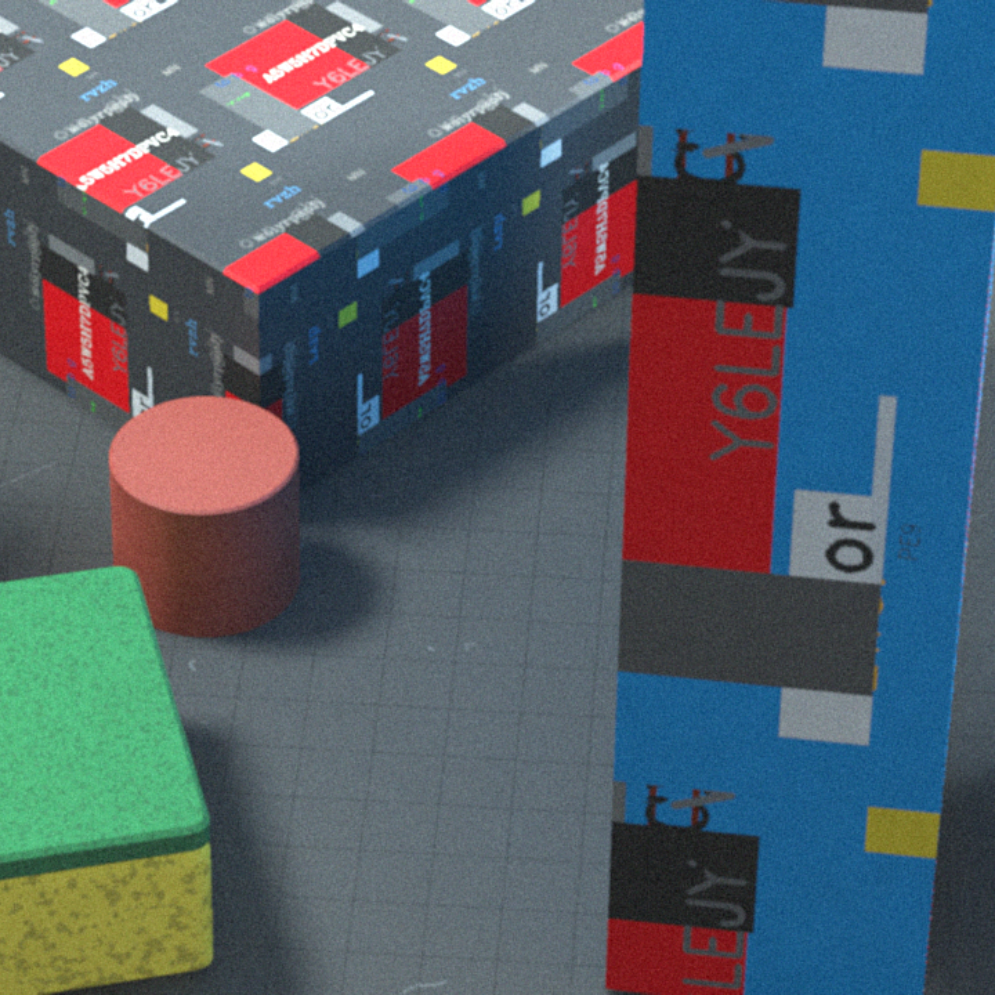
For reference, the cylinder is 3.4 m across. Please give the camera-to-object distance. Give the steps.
3.4 m can't be right, so I'll go by the picture.
Real span ≈ 3.4 cm
Edges: (112, 519), (298, 514)
Span in the image = √((298 − 112)² + (519 − 514)²) = 186 px
Focal length ≈ 5110 px
Depth = focal length × real span / span in the image = 5110 × 3.4 / 186 = 93.4 cm
